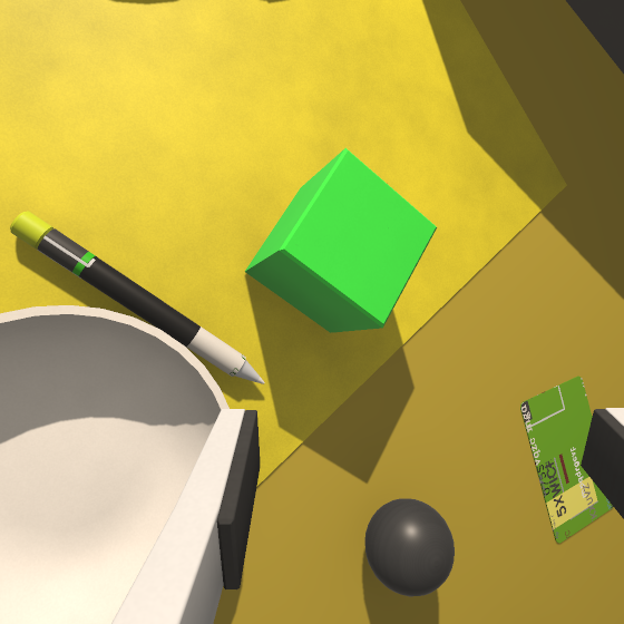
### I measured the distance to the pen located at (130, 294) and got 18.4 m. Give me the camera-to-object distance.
That 18.4 m doesn't fit this picture. I'd estimate 18.4 centimetres.

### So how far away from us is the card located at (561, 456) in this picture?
28 centimetres

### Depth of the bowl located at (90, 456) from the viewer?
17.9 centimetres

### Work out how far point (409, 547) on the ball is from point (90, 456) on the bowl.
13.3 centimetres

